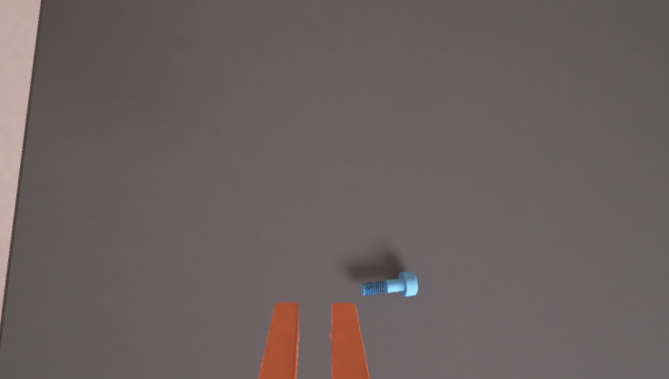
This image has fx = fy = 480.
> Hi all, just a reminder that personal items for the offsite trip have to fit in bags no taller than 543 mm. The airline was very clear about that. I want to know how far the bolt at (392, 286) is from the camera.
232 mm.
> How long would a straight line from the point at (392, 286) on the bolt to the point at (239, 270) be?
73 mm.
